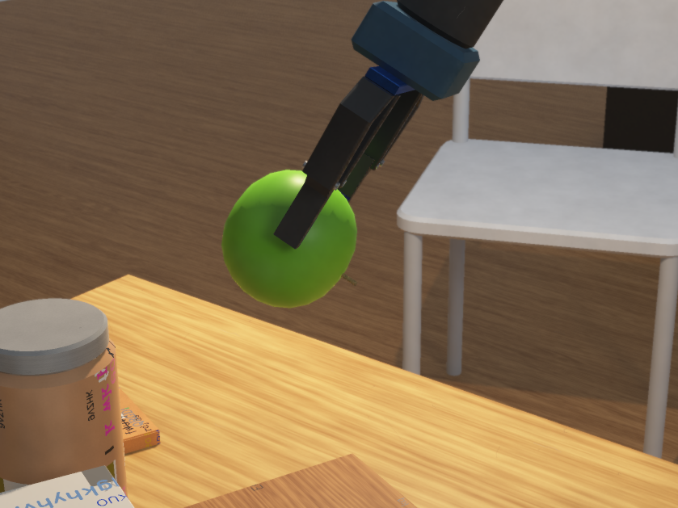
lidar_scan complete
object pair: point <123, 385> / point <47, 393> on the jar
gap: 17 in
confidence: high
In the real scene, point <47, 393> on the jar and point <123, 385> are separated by 17 in, point to point.
